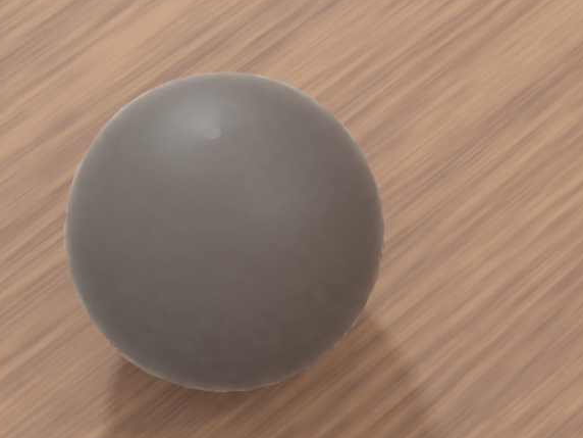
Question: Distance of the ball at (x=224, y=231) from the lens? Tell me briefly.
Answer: About 12.1 in.

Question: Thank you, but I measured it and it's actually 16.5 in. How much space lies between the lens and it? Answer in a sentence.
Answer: That's given as 16.5 in.

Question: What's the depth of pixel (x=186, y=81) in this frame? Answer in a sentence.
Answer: The camera is 17.7 in from pixel (x=186, y=81).

